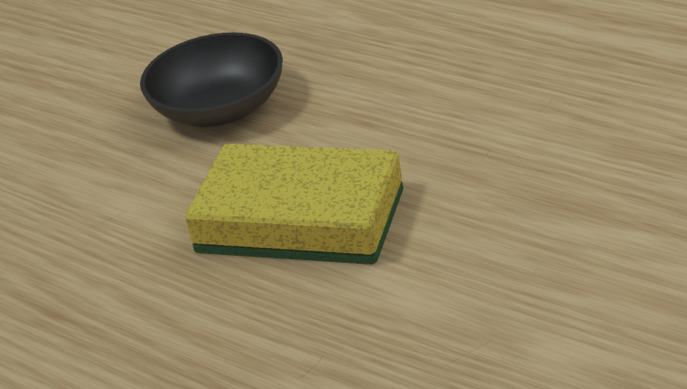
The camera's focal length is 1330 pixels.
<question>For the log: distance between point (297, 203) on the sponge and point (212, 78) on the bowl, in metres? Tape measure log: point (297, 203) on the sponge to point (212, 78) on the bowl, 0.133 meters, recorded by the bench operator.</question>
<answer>I get 0.133 meters.</answer>
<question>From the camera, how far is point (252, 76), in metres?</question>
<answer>That's 0.616 meters.</answer>
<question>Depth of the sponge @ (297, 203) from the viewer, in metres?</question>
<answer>That's 0.509 meters.</answer>
